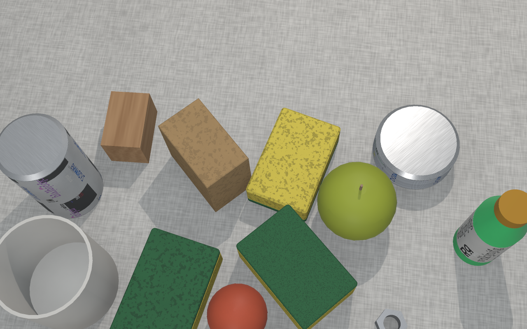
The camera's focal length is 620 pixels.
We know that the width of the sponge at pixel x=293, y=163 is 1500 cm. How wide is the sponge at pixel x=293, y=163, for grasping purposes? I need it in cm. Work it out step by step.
1500 cm can't be right, so I'll go by the picture.
Depth ≈ 63.4 cm
Opposite edges: (262, 151), (324, 176)
Size in pixels = √((324 - 262)² + (176 - 151)²) = 67 px
Actual size = depth · size in pixels / focal length = 63.4 · 67 / 620 = 6.9 cm
